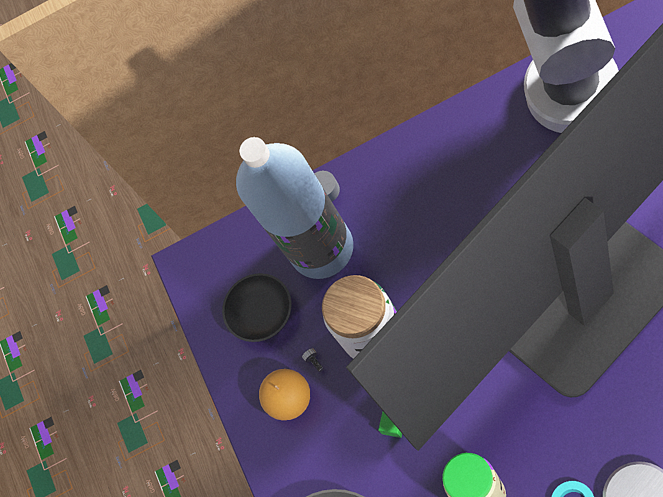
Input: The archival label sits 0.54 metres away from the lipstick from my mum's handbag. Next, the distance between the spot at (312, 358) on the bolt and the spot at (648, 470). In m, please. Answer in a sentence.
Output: Measured in 3D, the distance from the spot at (312, 358) on the bolt to the spot at (648, 470) is 0.44 metres.
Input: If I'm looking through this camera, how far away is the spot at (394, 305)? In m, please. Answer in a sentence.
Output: The range from the camera to the spot at (394, 305) is 1.68 metres.
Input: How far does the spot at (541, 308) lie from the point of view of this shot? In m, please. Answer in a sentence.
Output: The range from the camera to the spot at (541, 308) is 1.51 metres.
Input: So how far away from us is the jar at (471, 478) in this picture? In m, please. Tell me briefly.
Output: The jar at (471, 478) is at a depth of 1.45 metres.
